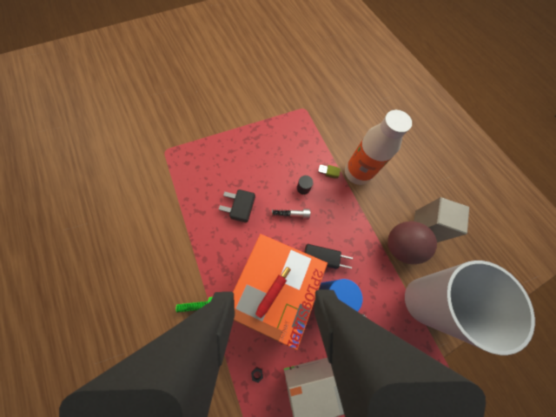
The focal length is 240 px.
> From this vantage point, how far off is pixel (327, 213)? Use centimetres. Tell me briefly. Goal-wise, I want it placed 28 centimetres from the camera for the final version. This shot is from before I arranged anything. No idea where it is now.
Roughly 35 centimetres from the viewpoint.
